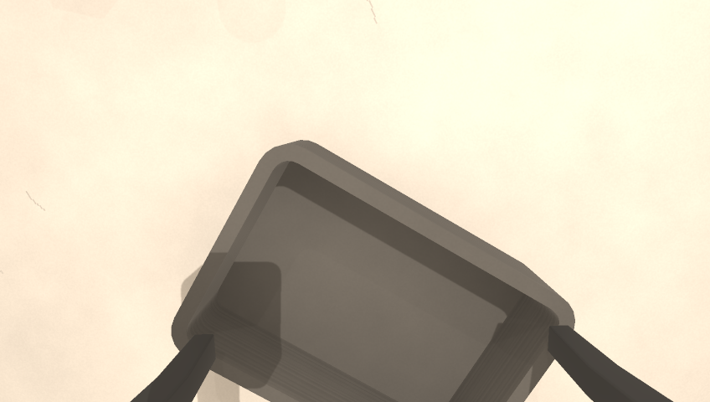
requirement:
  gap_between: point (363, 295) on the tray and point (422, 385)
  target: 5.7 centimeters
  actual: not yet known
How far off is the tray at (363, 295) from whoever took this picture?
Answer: 18.2 centimeters
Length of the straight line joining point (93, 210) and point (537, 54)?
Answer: 18.4 centimeters
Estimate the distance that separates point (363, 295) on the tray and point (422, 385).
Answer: 4.7 centimeters
